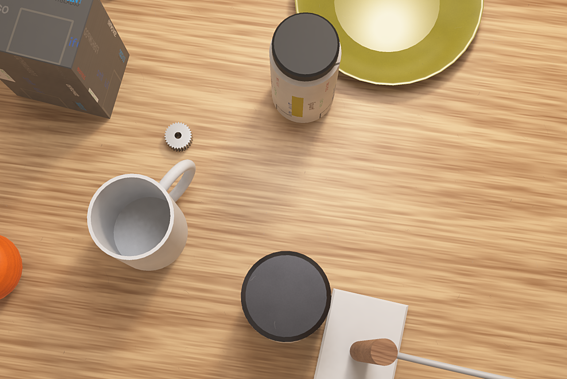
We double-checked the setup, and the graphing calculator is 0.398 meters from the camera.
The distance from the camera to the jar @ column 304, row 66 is 0.694 meters.
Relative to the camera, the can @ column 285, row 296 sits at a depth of 0.692 meters.
